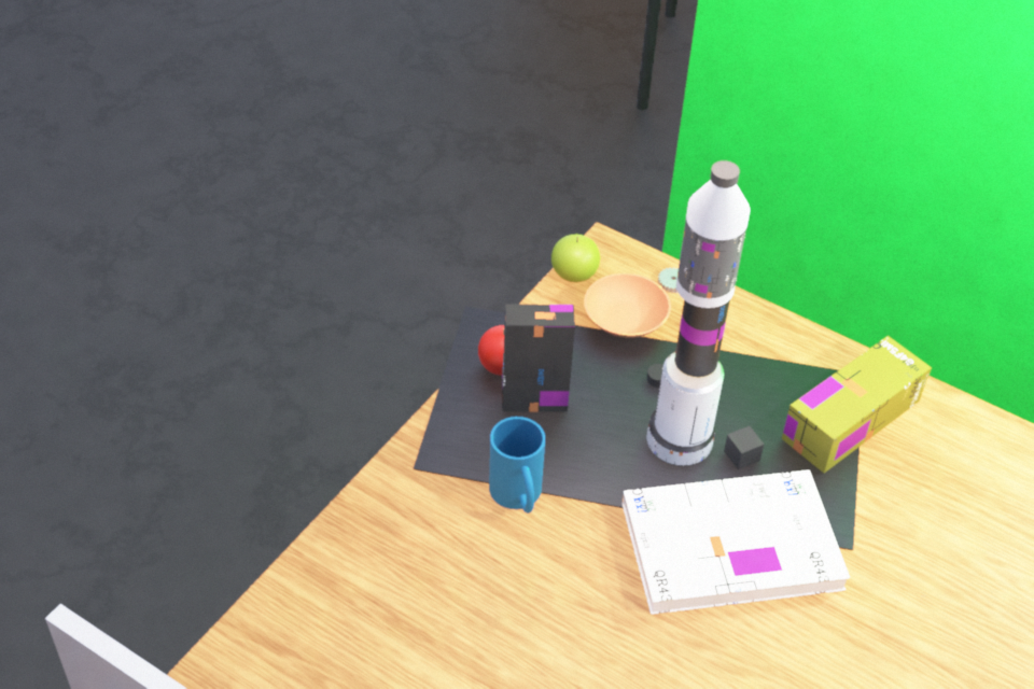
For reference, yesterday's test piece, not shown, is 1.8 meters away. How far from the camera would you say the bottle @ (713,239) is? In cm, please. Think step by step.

True span ≈ 6.6 cm
Edges: (684, 228), (743, 239)
Apparent span = √((743 - 684)² + (239 - 228)²) = 60 px
Focal length ≈ 1480 px
Depth = focal length × true span / apparent span = 1480 × 6.6 / 60 = 162.8 cm
